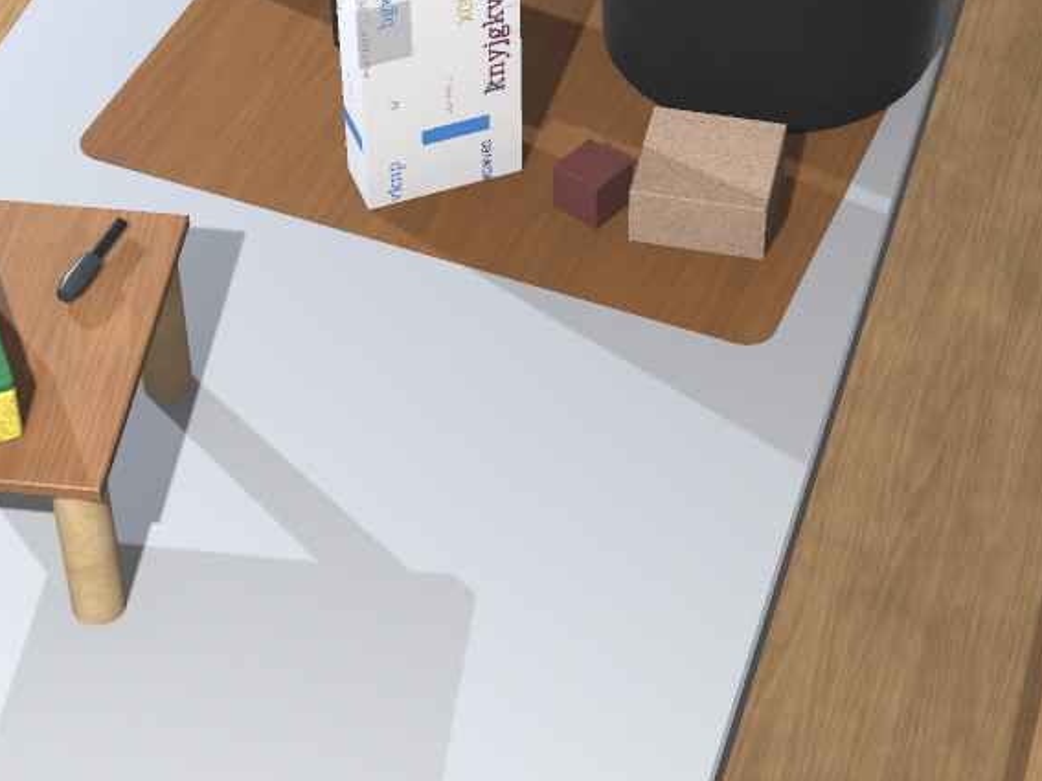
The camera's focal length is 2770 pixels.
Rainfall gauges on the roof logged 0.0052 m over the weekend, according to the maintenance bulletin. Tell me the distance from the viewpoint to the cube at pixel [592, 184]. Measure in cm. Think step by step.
True span ~ 4.4 cm
Opposite edges: (557, 163), (626, 203)
Apparent span = sqrt((626 - 557)**2 + (203 - 163)**2) = 80 px
Depth = focal length * true span / apparent span = 2770 * 4.4 / 80 = 152.4 cm
